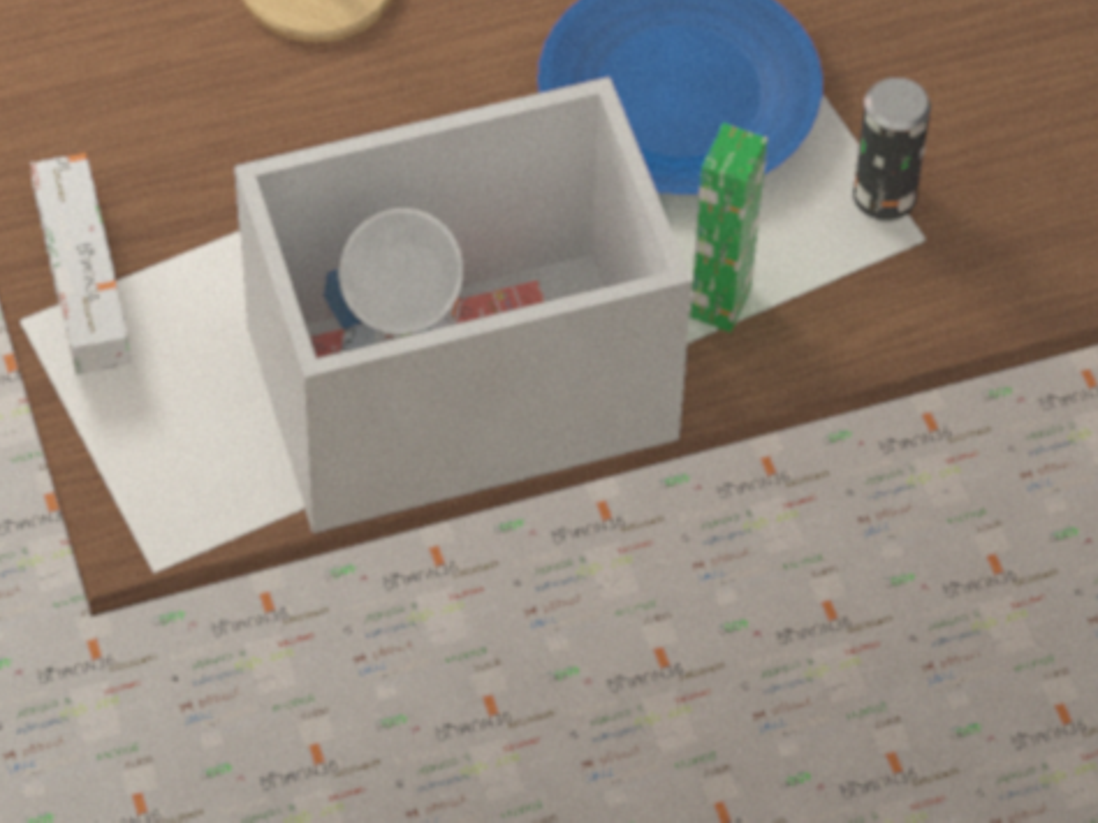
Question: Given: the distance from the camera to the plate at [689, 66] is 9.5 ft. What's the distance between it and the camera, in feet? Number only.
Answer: 9.5

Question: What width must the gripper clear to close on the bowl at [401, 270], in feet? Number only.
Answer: 0.3

